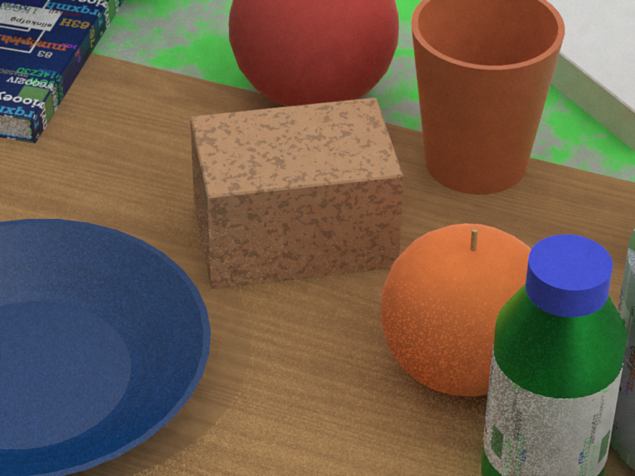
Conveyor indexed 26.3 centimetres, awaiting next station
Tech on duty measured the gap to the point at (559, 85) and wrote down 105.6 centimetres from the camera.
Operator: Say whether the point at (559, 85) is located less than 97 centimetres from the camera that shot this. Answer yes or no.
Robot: no
